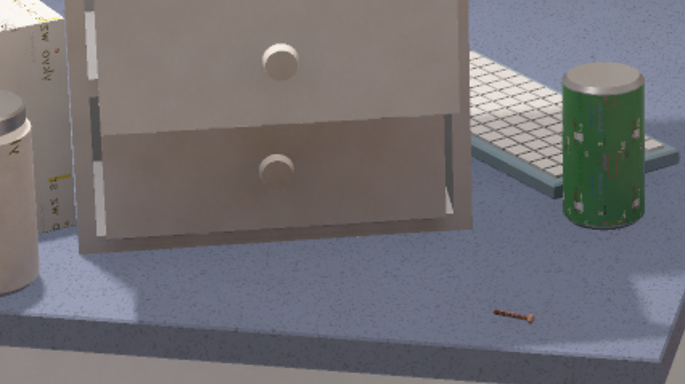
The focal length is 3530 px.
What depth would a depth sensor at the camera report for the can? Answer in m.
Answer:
2.79
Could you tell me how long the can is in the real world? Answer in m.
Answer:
0.13
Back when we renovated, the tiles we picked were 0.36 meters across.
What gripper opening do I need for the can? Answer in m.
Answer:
0.06
